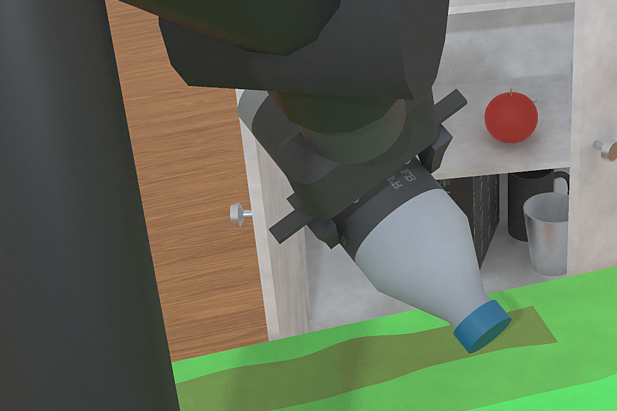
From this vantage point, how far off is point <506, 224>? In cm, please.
~194 cm
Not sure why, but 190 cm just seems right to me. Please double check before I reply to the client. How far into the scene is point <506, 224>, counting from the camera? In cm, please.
~194 cm
